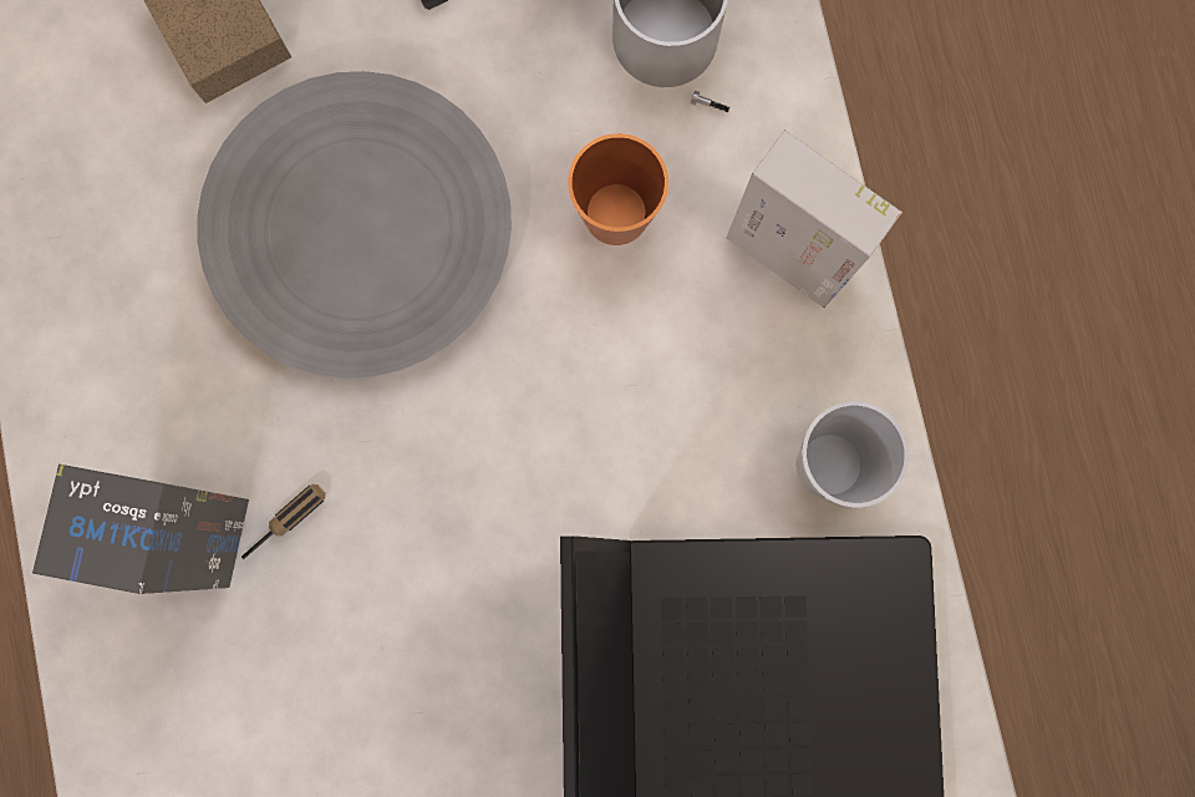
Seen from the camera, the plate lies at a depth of 1.028 m.
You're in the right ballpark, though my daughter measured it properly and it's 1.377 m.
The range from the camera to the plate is 1.377 m.
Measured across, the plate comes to 0.33 m.
